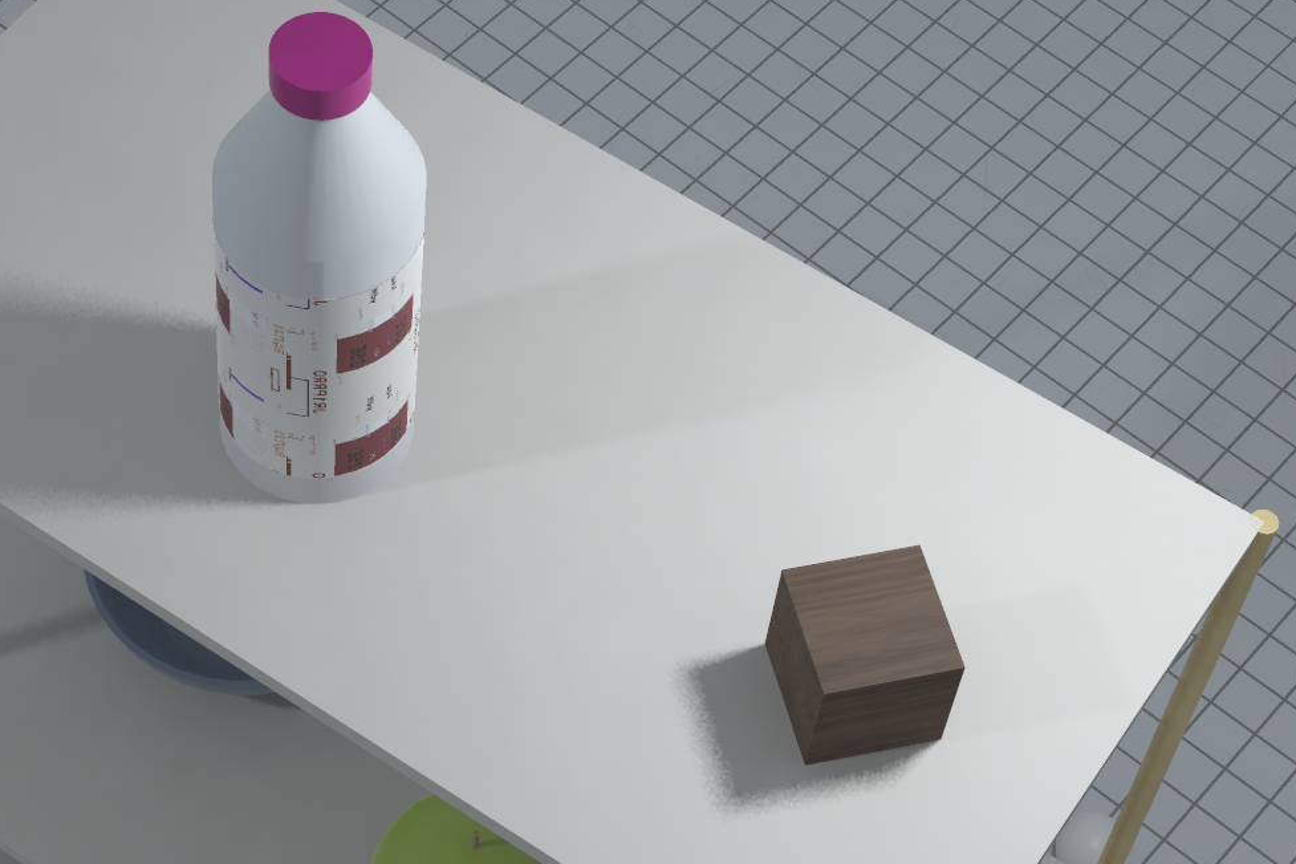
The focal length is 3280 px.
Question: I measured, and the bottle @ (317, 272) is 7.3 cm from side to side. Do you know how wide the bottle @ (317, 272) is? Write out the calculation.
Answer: Real span = 7.3 cm (your figure)
Answer: 7.3 cm
